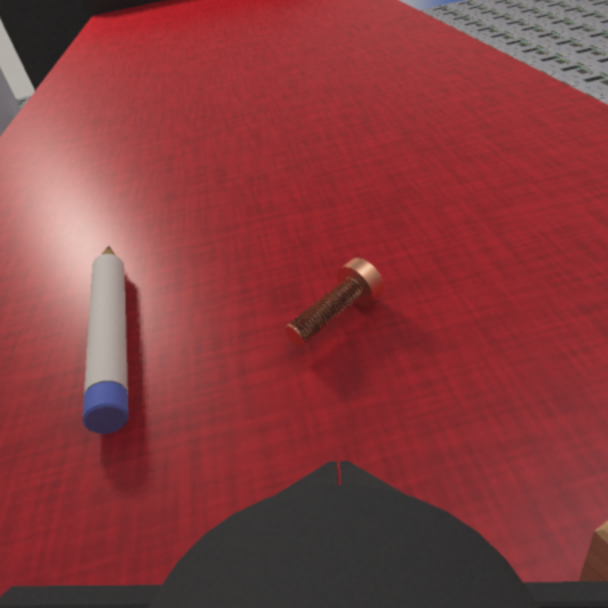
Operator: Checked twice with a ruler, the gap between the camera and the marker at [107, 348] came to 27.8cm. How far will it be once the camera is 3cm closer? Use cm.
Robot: 24.8
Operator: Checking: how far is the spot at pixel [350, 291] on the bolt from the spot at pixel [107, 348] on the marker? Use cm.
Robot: 12.8
